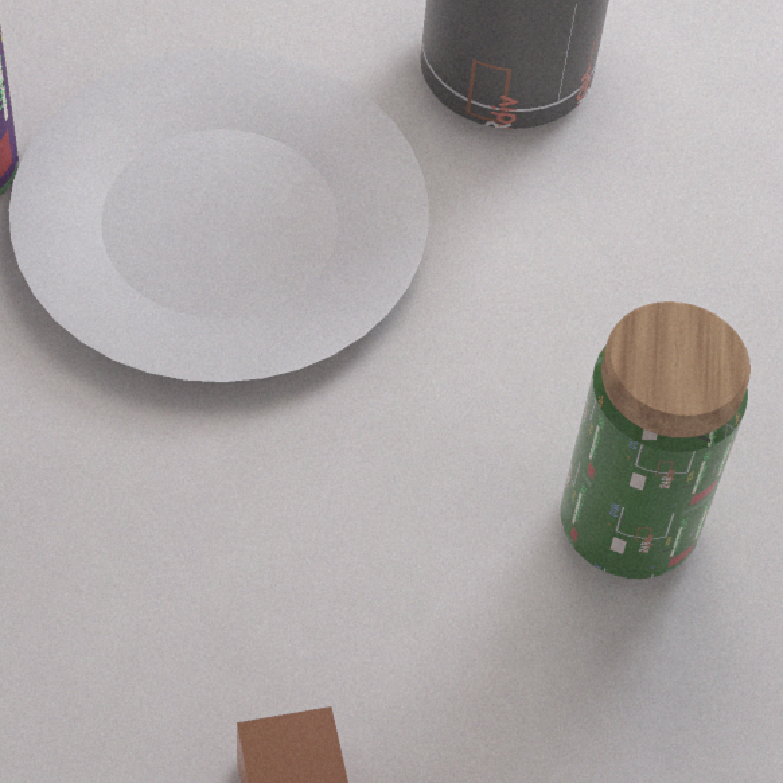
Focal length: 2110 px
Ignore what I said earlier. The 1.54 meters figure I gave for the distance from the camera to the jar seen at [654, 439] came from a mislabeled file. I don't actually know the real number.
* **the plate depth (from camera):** 1.026 meters
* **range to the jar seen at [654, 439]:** 0.826 meters
